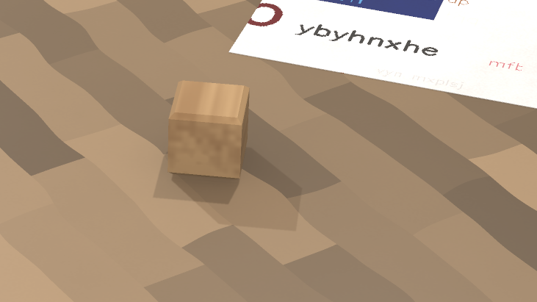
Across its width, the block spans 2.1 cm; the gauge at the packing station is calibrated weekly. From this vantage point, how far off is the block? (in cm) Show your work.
True size ≈ 2.1 cm (your figure)
Opposite edges: (168, 126), (247, 133)
Size in the image = √((247 − 168)² + (133 − 126)²) = 79 px
Focal length ≈ 1950 px
Distance from the camera = focal length × true size ÷ size in the image = 1950 × 2.1 ÷ 79 = 51.8 cm
